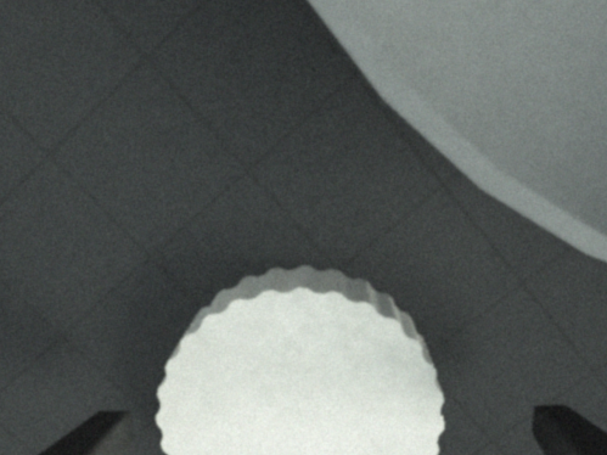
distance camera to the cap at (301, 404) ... 10.6 cm
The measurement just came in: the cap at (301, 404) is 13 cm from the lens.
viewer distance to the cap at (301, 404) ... 13 cm
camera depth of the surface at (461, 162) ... 7.7 cm
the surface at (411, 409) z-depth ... 12.9 cm
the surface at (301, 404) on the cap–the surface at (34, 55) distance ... 10.6 cm
